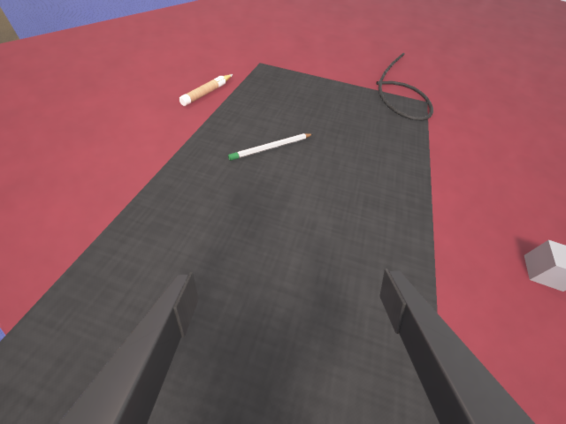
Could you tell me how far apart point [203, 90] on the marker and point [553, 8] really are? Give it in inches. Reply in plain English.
54.8in or so.
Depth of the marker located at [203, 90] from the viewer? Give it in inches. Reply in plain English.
15.9in from the camera.
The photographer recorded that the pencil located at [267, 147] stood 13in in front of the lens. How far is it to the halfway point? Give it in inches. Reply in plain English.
That would be 6.5in.
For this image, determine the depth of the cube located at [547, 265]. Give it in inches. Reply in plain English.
The depth is 9.3in.
